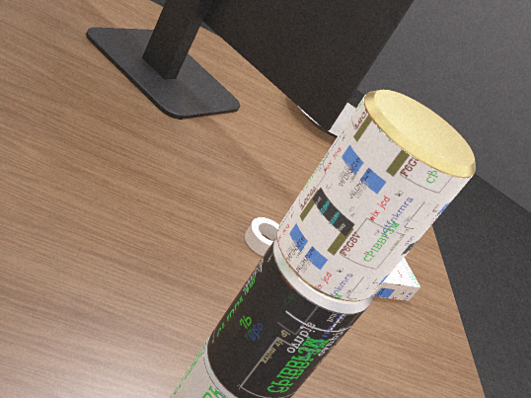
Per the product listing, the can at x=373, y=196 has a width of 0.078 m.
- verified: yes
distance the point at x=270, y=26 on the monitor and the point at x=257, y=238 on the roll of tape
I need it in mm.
337 mm.

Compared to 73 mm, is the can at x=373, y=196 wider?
Yes.

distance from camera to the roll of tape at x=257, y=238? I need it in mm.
779 mm.

